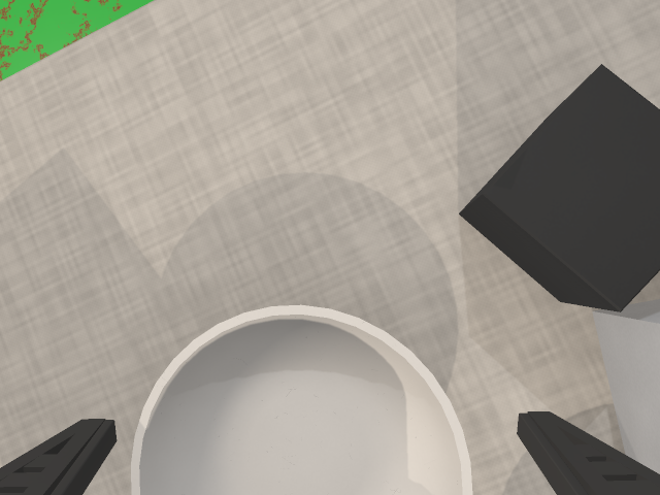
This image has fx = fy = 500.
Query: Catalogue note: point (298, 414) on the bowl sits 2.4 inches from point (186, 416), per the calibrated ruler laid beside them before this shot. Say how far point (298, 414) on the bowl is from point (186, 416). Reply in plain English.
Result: It comes to 2.4 inches.
